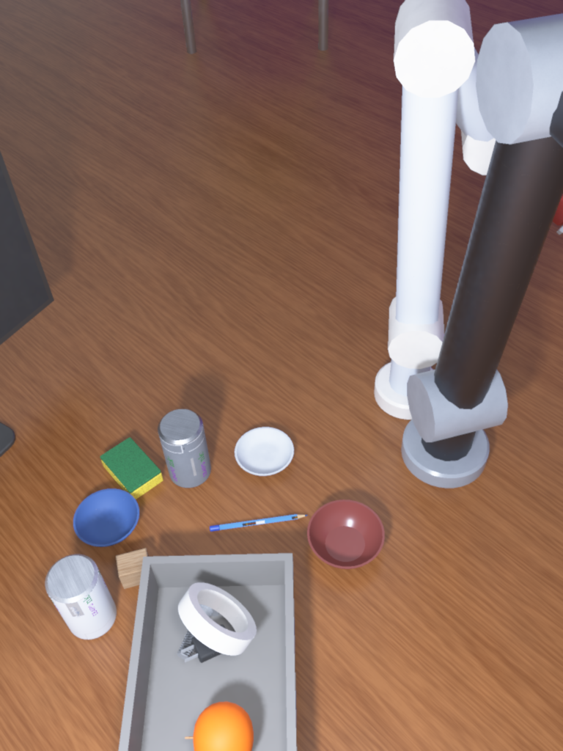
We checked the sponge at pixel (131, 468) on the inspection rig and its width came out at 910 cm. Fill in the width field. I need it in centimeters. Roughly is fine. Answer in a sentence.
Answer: About 6 cm, going by the photo. Is 910 cm a typo?
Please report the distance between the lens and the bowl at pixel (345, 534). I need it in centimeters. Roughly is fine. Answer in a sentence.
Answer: The depth is 107 cm.
